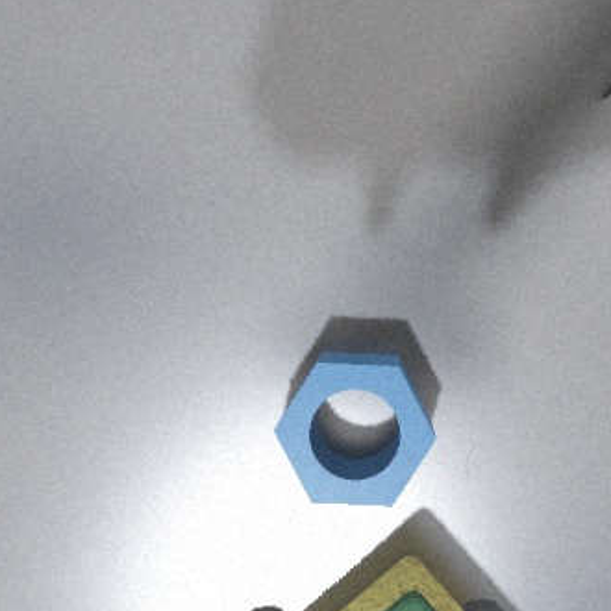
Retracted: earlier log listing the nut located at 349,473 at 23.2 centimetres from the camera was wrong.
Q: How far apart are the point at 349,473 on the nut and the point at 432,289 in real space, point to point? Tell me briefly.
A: 5.8 centimetres
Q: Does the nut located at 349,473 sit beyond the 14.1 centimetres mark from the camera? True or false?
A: True.
